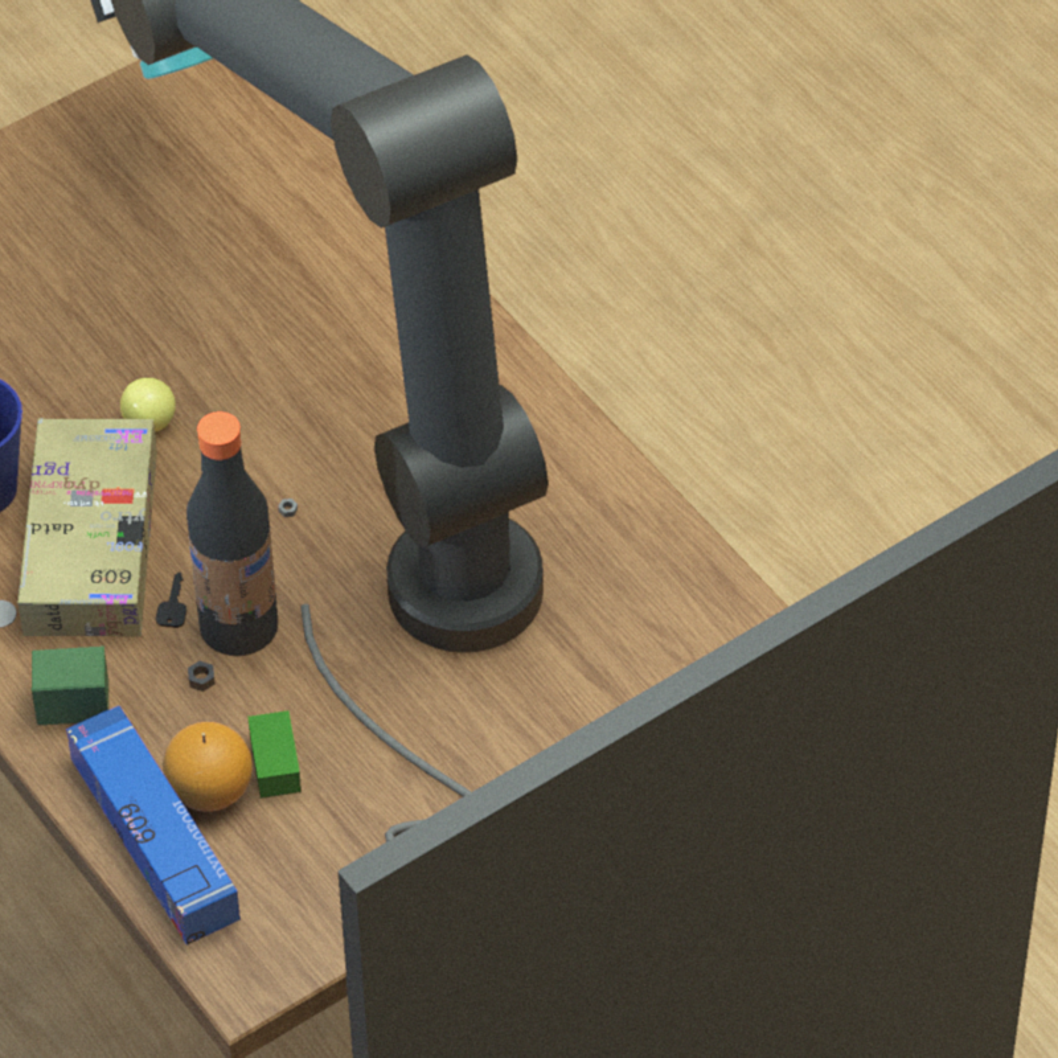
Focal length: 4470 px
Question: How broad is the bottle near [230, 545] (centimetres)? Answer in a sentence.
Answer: The true width of the bottle near [230, 545] is 6 cm.

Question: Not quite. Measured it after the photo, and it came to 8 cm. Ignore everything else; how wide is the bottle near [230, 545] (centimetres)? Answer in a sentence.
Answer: The physical width of the bottle near [230, 545] comes out to 8 cm.

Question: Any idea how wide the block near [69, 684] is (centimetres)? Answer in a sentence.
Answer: The width across the block near [69, 684] works out to 8 cm.

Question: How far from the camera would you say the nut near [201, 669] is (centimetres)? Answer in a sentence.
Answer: Measured from the camera, the nut near [201, 669] is 462 cm away.

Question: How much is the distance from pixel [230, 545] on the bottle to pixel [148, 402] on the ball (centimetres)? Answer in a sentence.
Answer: The direct distance between pixel [230, 545] on the bottle and pixel [148, 402] on the ball works out to 35 cm.

